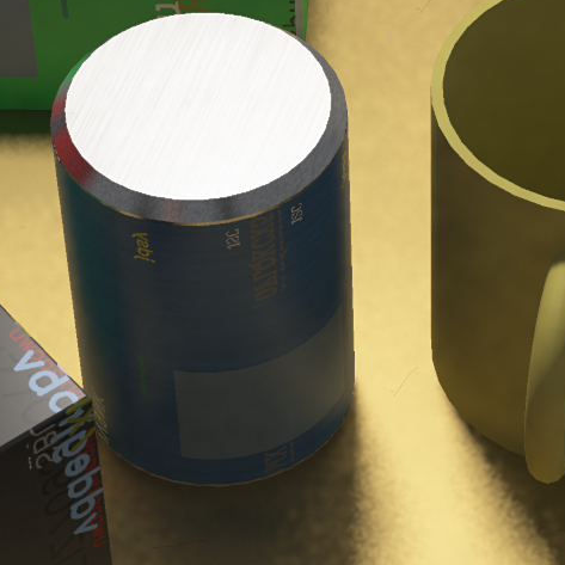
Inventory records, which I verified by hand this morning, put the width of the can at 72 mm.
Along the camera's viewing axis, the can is 773 mm out.
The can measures 72 mm across.
